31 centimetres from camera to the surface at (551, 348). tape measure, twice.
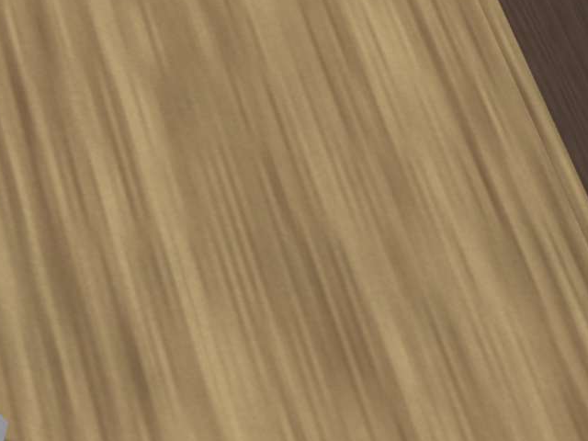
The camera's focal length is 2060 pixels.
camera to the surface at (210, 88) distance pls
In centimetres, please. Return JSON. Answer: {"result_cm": 32.2}
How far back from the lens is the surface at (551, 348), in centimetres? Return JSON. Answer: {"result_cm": 31}
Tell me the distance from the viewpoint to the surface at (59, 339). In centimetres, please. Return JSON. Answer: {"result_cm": 28.2}
